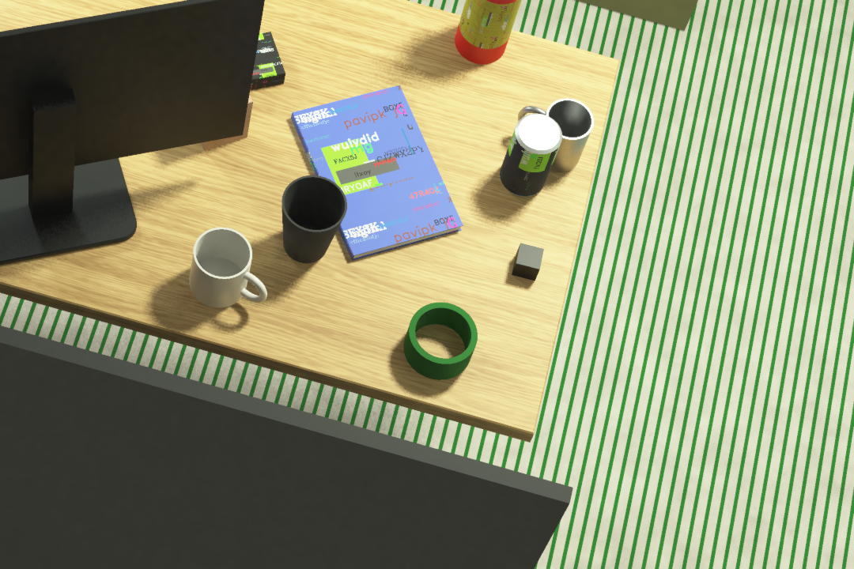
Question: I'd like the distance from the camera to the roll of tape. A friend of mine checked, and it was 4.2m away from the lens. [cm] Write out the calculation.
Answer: Depth = 420.0 cm (from the question)
So the depth is 420.0 cm.
